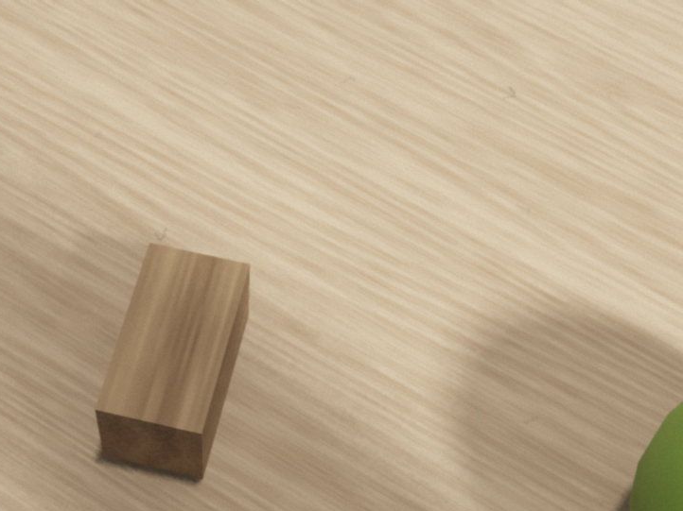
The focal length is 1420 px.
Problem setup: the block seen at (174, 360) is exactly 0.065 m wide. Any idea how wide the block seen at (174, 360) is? 0.065 m
